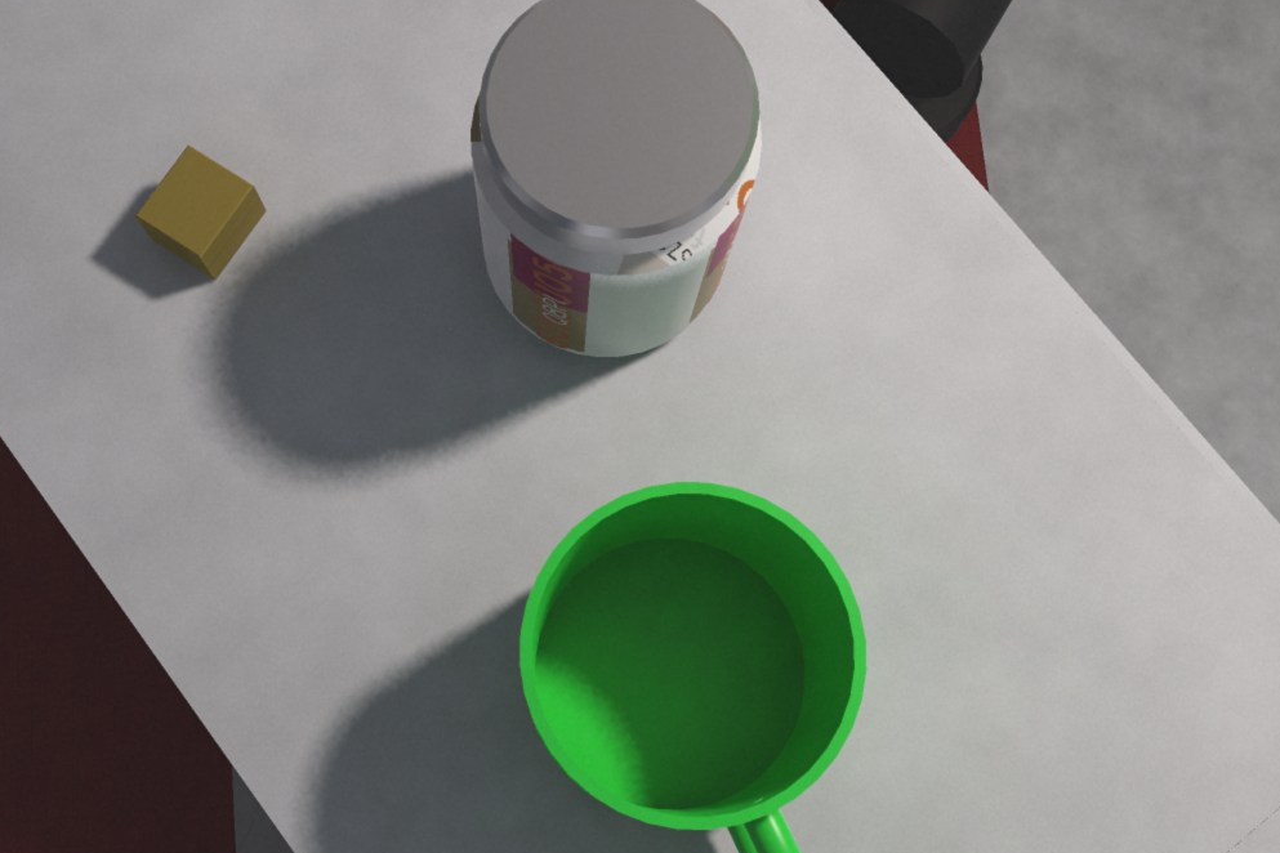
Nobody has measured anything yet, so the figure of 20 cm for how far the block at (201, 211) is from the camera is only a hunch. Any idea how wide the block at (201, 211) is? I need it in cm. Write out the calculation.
Depth: about 44.6 cm
Edges: (161, 182), (243, 242)
Span in the image = sqrt((243 - 161)^2 + (242 - 182)^2) = 102 px
Focal length: about 1450 px
Physical span = depth * span in the image / focal length = 44.6 * 102 / 1450 = 3.1 cm
